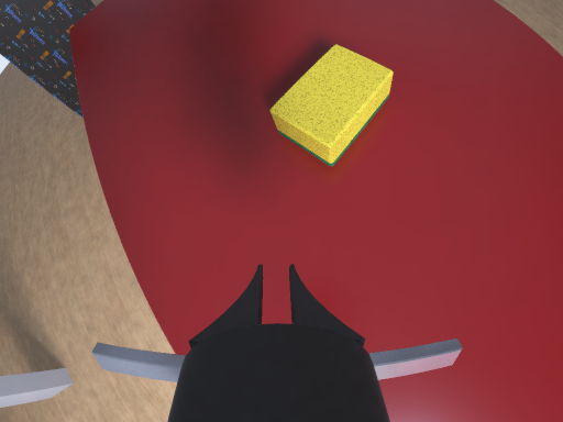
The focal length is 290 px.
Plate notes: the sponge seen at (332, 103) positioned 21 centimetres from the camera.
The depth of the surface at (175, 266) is 24 centimetres.
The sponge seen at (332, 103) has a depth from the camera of 21 centimetres.
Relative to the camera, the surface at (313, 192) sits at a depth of 23.3 centimetres.
